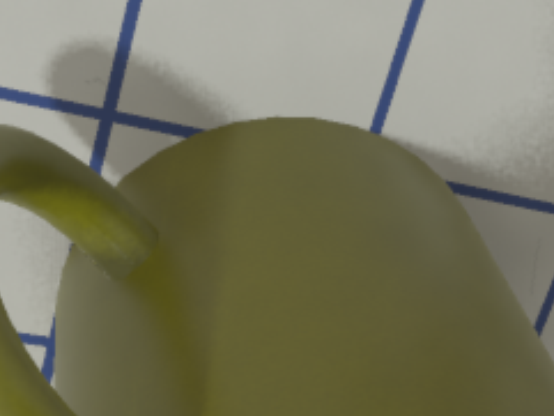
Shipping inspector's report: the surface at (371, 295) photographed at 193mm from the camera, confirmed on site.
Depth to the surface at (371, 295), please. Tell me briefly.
According to the information above, 193mm.
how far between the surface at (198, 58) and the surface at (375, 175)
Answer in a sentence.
I get 41mm.
